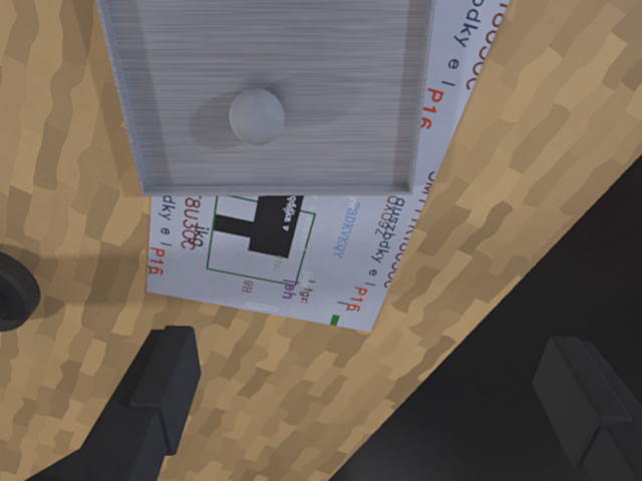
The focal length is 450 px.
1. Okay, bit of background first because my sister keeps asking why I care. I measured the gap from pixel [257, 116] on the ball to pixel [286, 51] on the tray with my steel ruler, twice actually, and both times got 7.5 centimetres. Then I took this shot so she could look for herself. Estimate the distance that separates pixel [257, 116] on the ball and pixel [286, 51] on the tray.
7.5 centimetres
